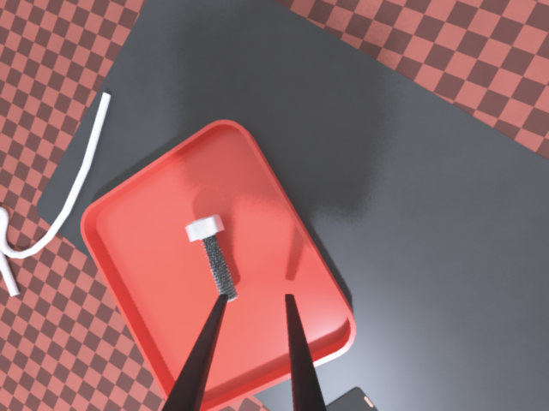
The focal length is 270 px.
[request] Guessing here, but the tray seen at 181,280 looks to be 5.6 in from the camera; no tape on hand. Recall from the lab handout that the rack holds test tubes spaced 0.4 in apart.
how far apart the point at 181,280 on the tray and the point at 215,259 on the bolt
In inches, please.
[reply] 1.6 in
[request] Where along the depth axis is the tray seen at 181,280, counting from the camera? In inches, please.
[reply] 7.6 in
